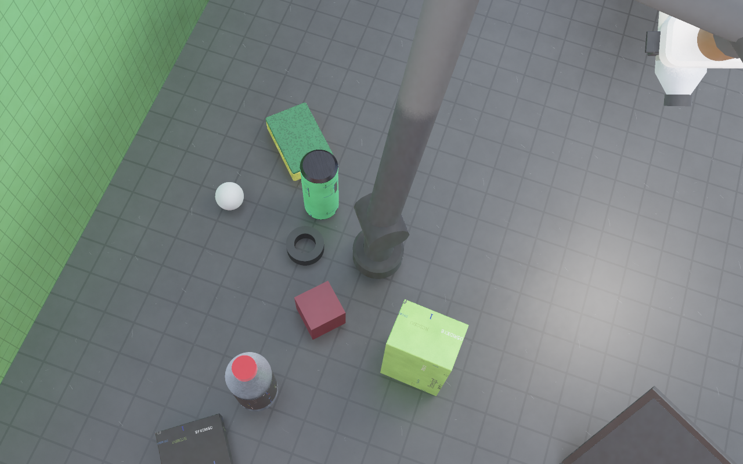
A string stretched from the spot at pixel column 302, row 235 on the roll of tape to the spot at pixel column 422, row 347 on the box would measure 306 millimeters.
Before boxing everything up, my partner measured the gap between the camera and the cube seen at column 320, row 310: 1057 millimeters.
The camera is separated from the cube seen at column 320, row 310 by 1057 millimeters.
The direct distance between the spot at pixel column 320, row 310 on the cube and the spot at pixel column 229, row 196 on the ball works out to 228 millimeters.
